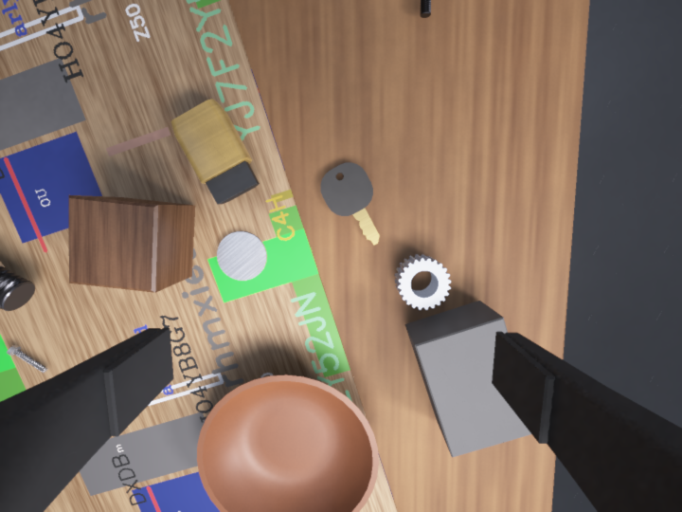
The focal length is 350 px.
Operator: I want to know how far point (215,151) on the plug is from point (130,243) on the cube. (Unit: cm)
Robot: 5.5 cm.
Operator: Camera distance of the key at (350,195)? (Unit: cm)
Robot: 17.5 cm.
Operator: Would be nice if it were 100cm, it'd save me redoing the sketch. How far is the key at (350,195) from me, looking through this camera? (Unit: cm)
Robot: 17.5 cm.
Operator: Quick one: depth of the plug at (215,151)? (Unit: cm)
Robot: 16.1 cm.
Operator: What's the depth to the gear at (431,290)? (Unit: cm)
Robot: 17.6 cm.
